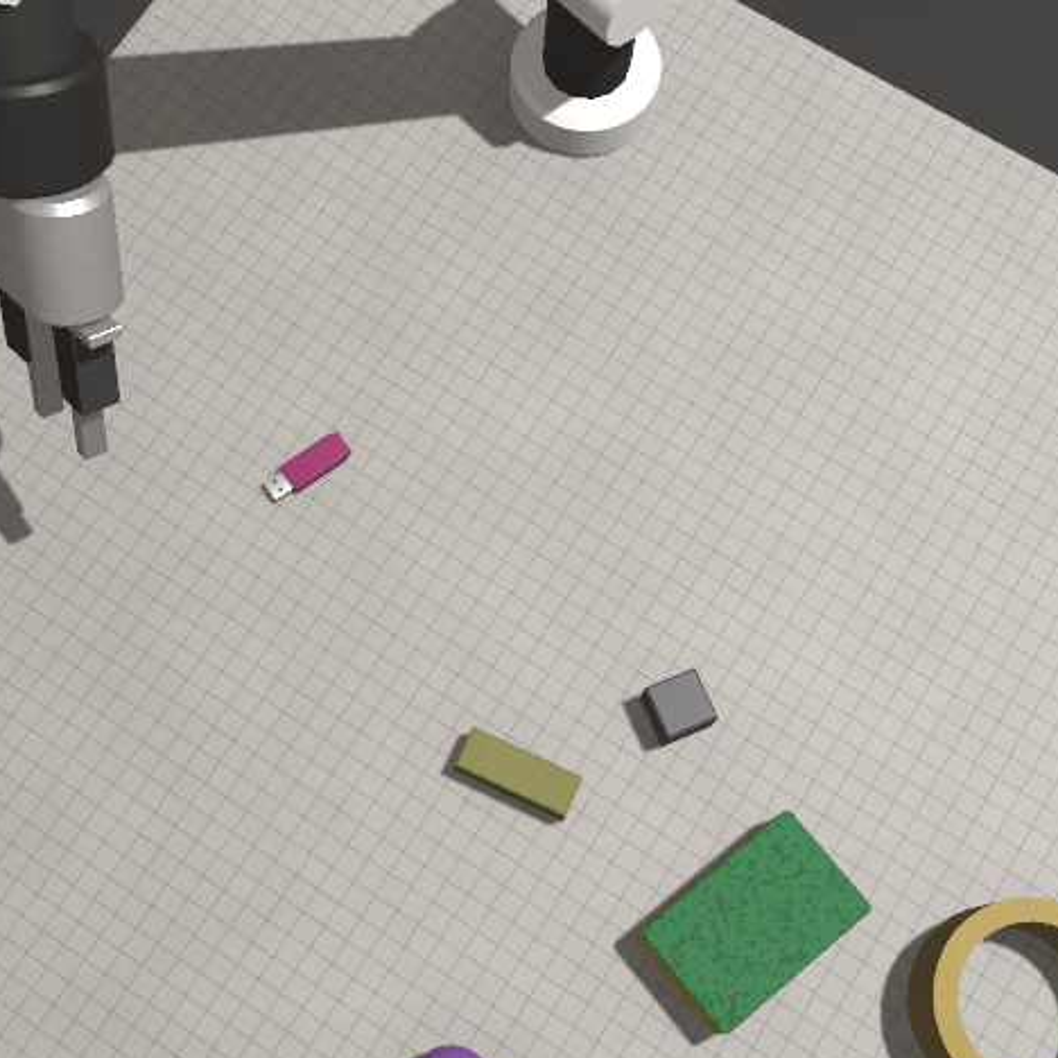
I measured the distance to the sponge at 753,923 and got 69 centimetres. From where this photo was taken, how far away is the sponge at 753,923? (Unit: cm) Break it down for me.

Distance = 69.0 cm (your figure)
No estimate is needed, so the answer is 69.0 cm.
